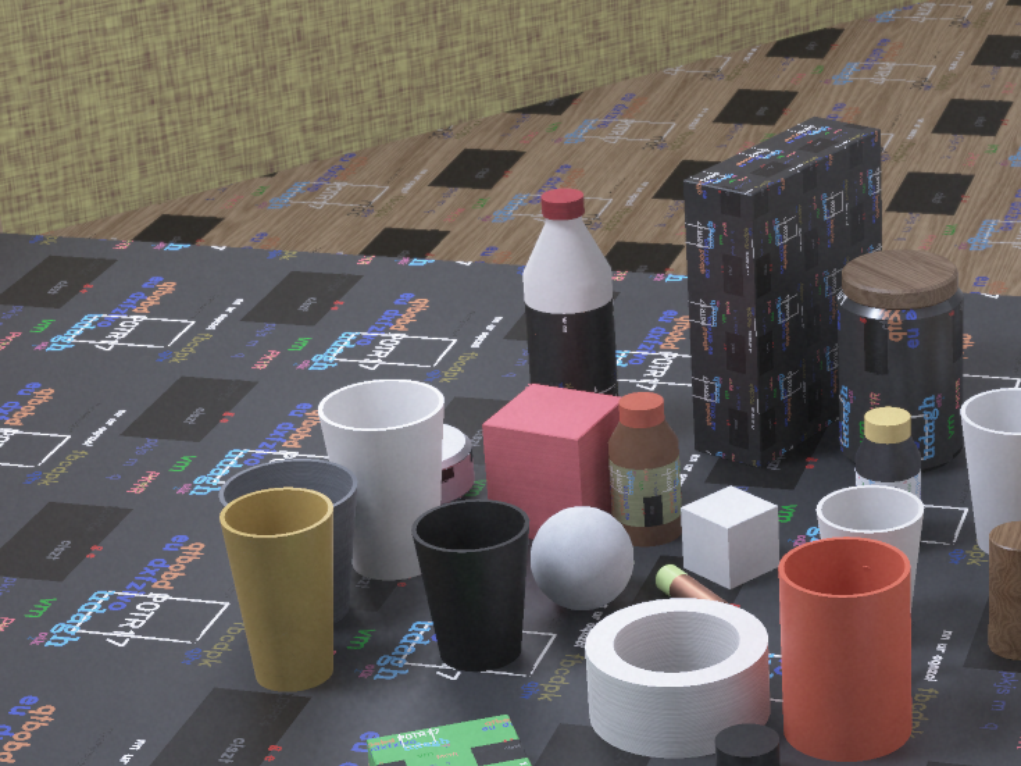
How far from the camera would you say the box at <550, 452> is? 1.91 metres
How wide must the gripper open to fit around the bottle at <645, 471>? 0.05 metres
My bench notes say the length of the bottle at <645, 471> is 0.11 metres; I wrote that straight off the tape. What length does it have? 0.11 metres
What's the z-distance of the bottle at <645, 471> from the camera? 2.03 metres
